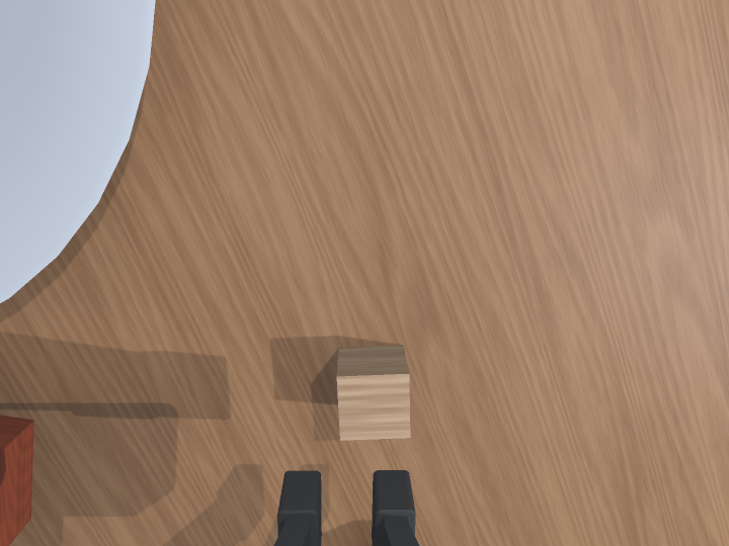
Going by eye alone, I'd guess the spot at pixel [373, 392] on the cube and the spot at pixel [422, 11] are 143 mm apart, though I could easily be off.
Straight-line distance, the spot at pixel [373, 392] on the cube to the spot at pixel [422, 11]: 118 mm.
